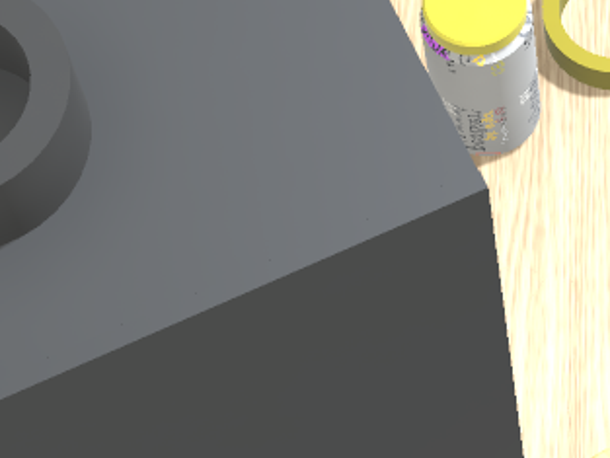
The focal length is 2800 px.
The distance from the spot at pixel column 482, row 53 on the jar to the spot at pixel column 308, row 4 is 0.436 metres.
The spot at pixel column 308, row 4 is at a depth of 1.25 metres.
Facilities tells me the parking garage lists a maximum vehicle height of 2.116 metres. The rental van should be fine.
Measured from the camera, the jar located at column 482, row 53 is 1.673 metres away.
